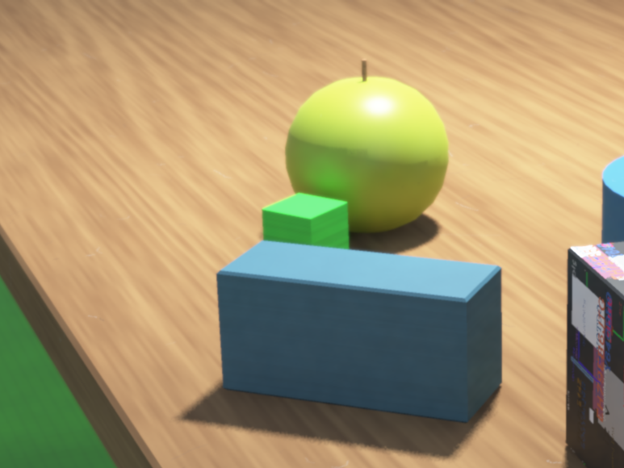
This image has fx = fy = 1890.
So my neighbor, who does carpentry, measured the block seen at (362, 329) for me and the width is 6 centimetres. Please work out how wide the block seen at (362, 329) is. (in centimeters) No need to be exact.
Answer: 6 centimetres.
